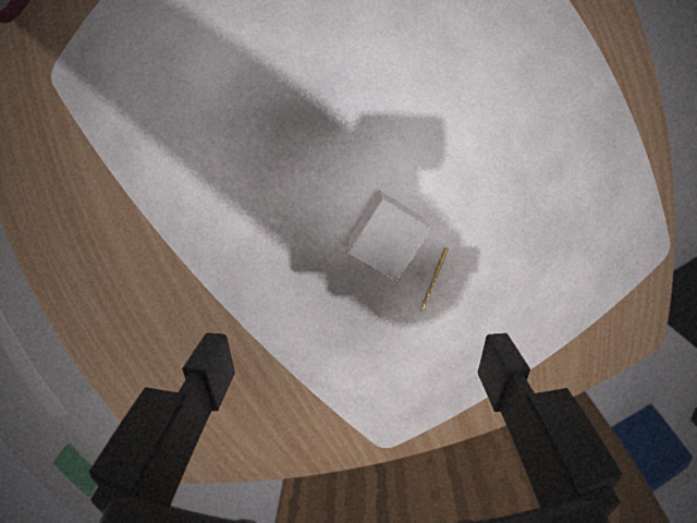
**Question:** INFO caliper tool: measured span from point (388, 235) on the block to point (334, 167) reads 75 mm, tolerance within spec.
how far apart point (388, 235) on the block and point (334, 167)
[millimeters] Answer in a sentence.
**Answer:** I get 75 mm.

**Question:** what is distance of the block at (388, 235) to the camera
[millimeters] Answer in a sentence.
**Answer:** That's 249 mm.

